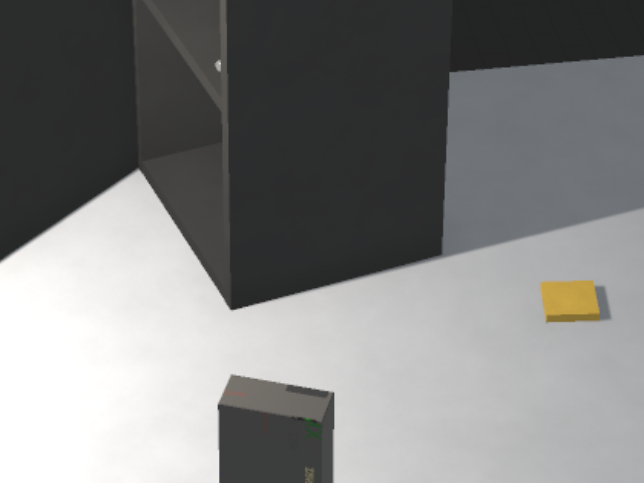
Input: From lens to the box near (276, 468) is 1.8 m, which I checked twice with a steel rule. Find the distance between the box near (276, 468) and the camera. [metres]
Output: 1.8 m.
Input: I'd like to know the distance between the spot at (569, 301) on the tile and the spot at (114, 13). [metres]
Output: 0.38 m.
